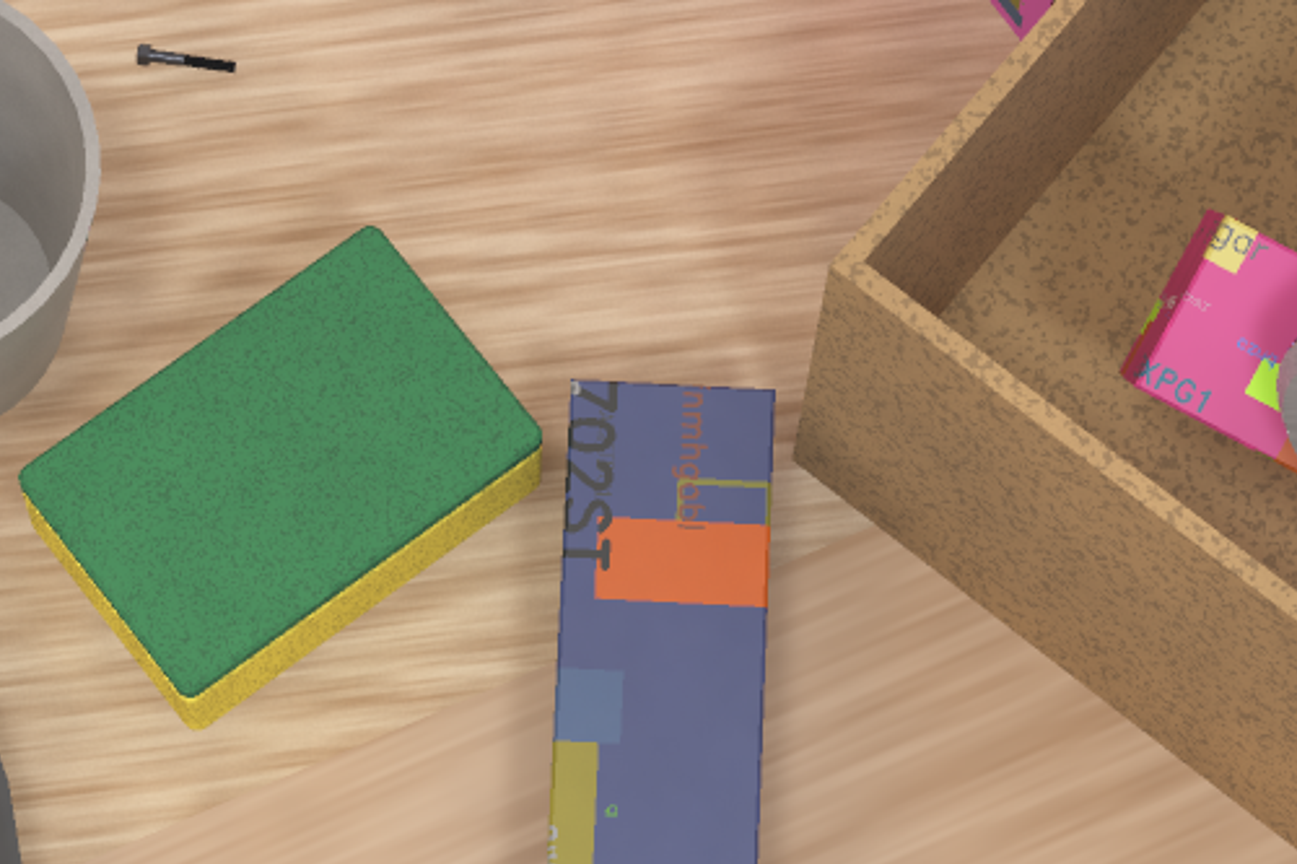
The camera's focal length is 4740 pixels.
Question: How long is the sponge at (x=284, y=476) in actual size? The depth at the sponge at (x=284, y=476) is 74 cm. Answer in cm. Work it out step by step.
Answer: Distance = 74.0 cm, as given
Edge pixels: (98, 608), (468, 341)
Apparent span = √((468 − 98)² + (608 − 341)²) = 456 px
Real span = distance × apparent span ÷ focal length = 74.0 × 456 ÷ 4740 = 7.1 cm
